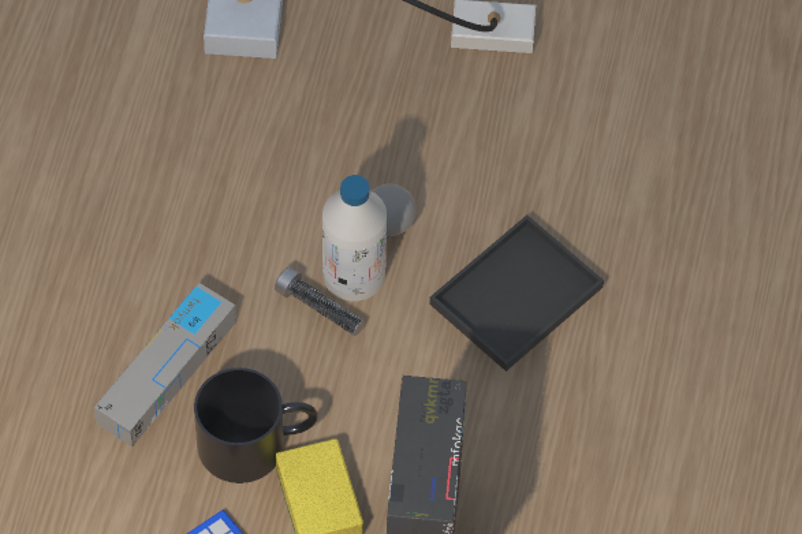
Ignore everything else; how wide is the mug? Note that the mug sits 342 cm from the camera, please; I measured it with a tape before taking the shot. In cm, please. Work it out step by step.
Distance from the camera = 342.0 cm (from the question)
Opposite edges: (202, 384), (275, 452)
Size in the image = sqrt((275 - 202)**2 + (452 - 384)**2) = 100 px
Focal length ~ 3310 px
True size = distance from the camera * size in the image / focal length = 342.0 * 100 / 3310 = 10.3 cm
